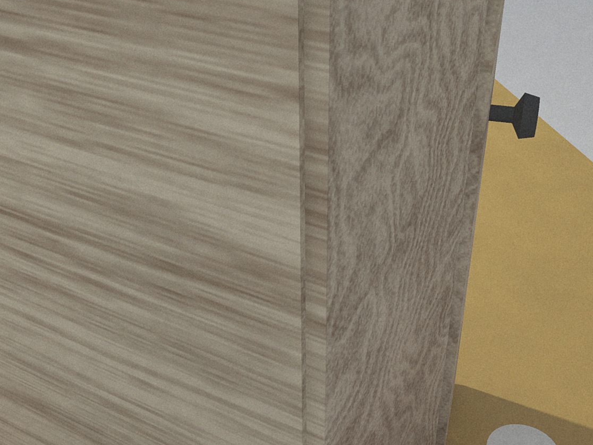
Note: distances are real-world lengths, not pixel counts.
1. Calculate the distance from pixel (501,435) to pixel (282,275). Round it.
Approx. 13 cm.
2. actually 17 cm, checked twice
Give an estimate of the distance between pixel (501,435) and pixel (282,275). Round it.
17 cm.
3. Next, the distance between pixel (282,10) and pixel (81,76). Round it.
Approx. 13 cm.
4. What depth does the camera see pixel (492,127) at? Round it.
Approx. 137 cm.
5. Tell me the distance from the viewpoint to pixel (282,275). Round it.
Approx. 38 cm.
